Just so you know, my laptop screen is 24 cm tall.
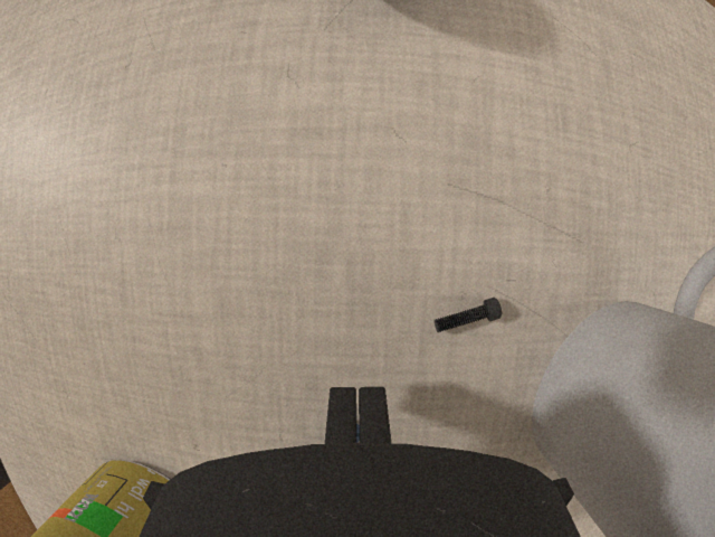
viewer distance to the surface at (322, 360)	11.7 cm
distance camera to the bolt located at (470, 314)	10.9 cm
